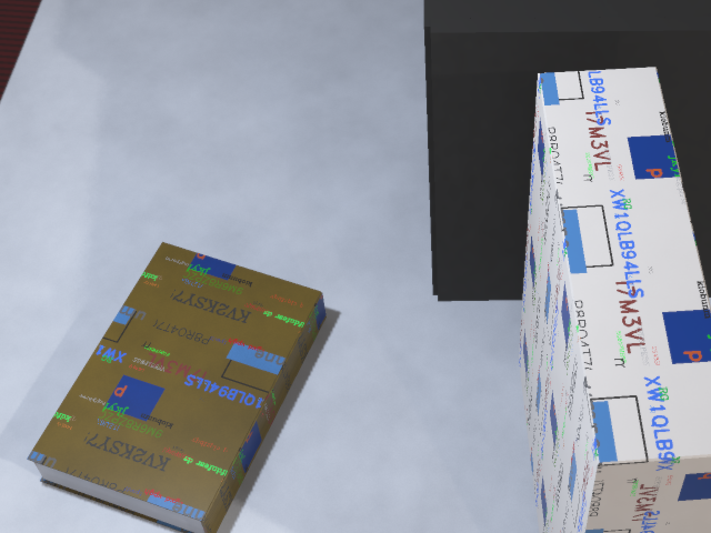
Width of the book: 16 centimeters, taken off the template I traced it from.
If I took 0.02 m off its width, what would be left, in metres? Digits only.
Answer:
0.14
